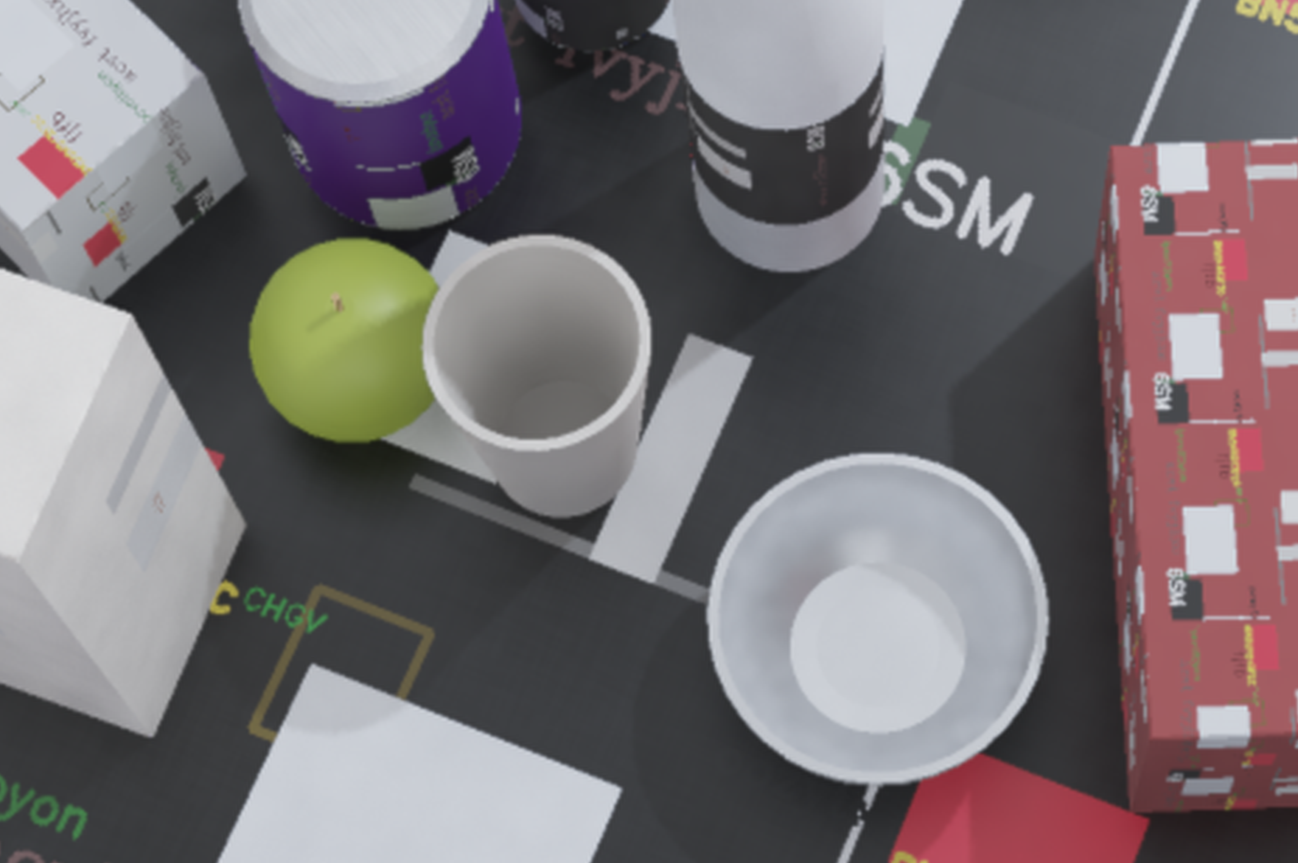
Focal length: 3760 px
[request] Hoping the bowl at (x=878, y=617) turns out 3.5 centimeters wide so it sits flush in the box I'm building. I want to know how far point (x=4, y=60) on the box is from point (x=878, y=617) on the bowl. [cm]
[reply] That's roughly 31.1 centimeters.
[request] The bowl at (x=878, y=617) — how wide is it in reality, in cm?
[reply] 9.9 centimeters wide.
